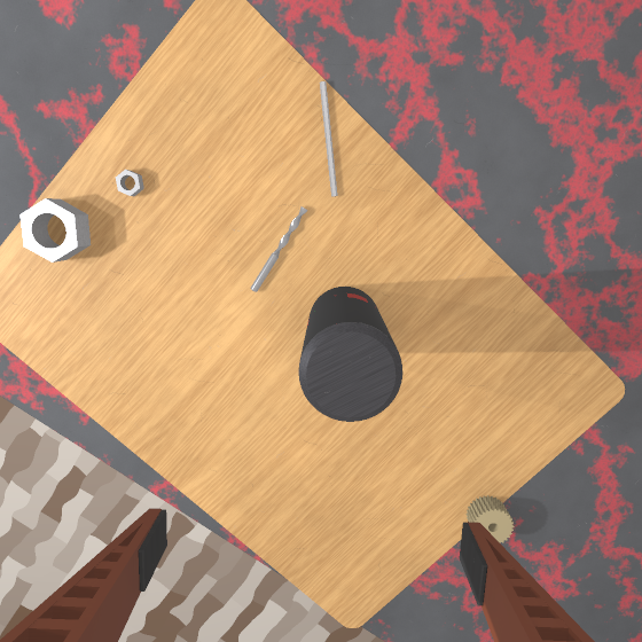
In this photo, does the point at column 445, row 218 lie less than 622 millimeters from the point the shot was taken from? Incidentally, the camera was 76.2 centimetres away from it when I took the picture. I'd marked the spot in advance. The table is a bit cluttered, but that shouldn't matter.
no
